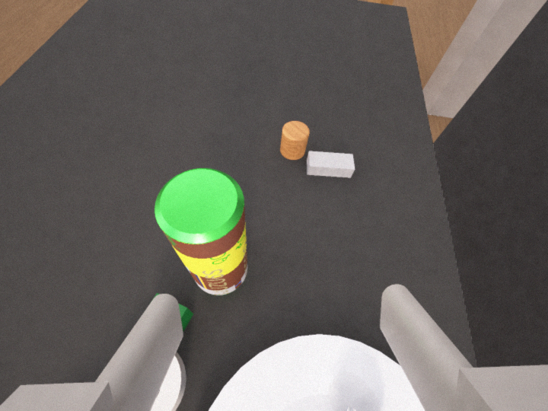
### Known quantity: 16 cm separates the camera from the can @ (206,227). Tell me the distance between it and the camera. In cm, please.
16 cm

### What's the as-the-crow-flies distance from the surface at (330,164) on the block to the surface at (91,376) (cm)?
31.4 cm

